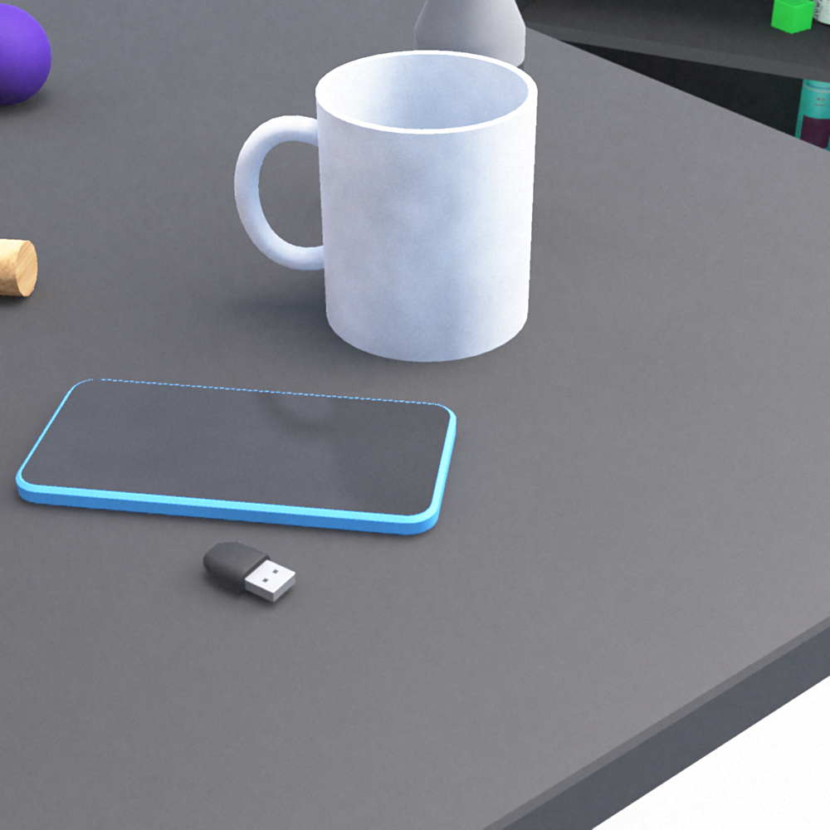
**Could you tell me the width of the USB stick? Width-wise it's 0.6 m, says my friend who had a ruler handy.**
About 0.6 inches, going by the photo. Is 0.6 m a typo?

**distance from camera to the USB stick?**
It's 18.5 inches away.

